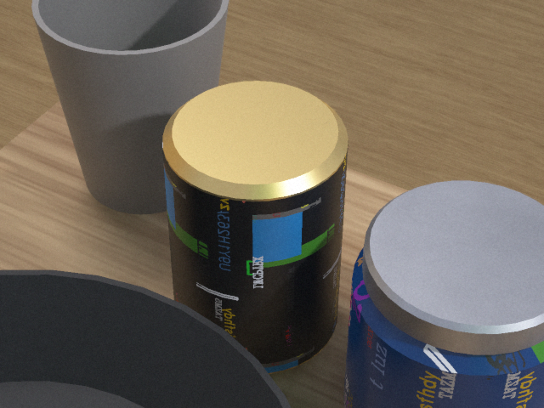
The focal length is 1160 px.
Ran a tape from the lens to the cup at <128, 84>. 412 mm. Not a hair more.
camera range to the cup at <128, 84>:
412 mm.
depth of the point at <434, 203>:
355 mm.
